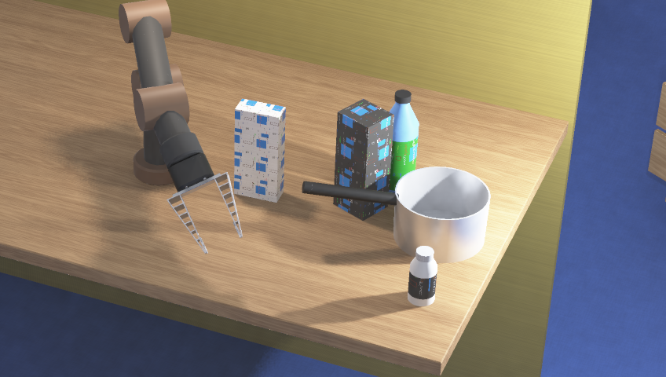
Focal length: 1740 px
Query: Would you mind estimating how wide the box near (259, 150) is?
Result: About 0.09 m.
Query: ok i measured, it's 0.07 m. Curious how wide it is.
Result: 0.07 m.
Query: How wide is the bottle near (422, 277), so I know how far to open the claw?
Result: About 0.03 m.
